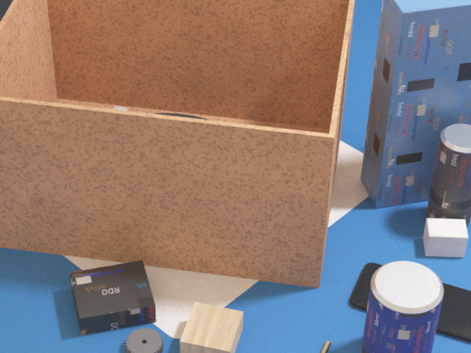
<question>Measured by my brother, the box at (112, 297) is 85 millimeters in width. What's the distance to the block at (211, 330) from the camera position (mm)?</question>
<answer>1184 millimeters</answer>
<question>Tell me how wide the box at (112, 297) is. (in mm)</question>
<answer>85 millimeters</answer>
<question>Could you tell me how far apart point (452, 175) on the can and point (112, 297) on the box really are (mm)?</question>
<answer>416 millimeters</answer>
